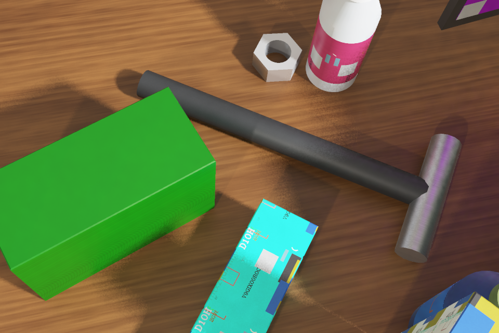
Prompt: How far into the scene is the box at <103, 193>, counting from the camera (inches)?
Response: 17

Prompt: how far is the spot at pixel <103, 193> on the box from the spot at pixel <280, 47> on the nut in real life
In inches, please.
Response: 9.5

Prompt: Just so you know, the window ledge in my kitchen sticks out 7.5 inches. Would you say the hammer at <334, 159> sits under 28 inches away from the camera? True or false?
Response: true

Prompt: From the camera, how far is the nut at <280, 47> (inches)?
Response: 23.3

